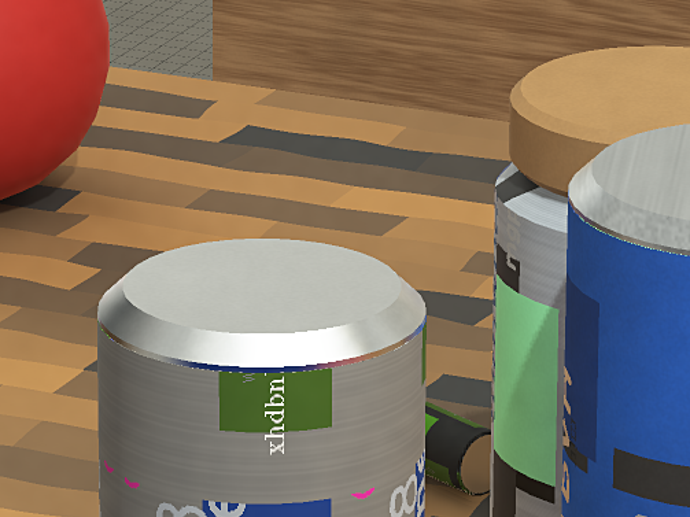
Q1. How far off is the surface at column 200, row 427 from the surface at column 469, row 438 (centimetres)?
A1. 28.7

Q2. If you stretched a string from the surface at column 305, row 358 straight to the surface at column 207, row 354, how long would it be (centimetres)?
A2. 1.5

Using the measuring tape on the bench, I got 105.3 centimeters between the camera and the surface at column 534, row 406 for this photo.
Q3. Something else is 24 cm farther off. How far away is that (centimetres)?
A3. 129.3

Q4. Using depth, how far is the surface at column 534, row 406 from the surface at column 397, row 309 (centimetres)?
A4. 17.1

